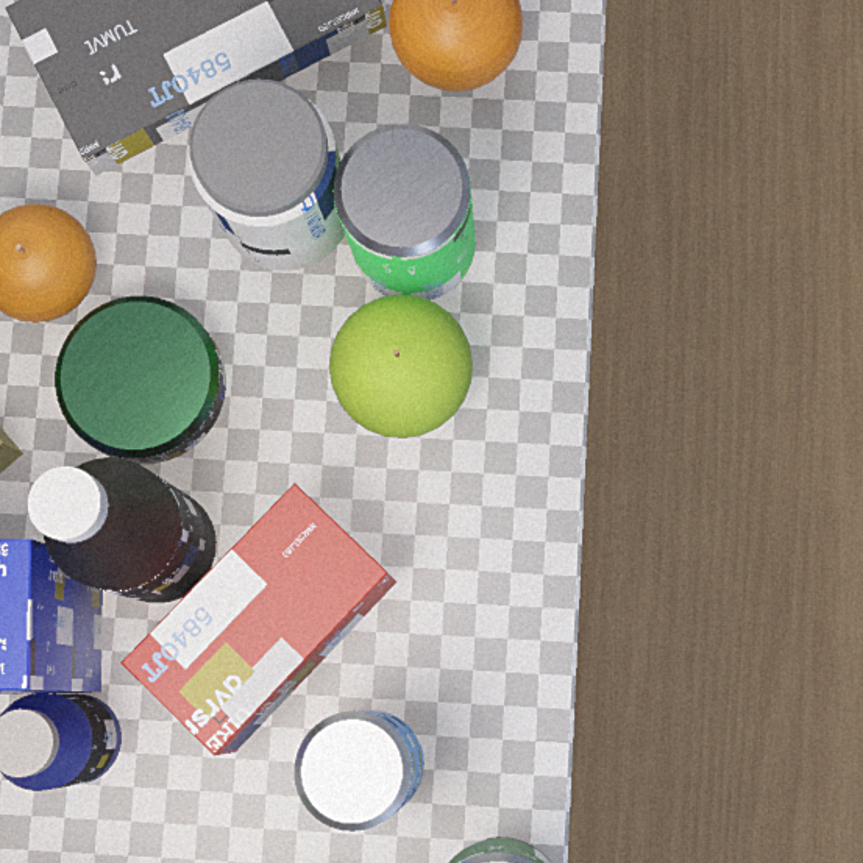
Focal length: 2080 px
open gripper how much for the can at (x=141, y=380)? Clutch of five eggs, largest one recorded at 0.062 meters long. about 0.088 meters
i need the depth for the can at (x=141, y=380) about 1.066 meters
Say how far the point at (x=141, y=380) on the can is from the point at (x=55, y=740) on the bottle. about 0.2 meters
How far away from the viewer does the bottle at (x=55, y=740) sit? about 0.949 meters
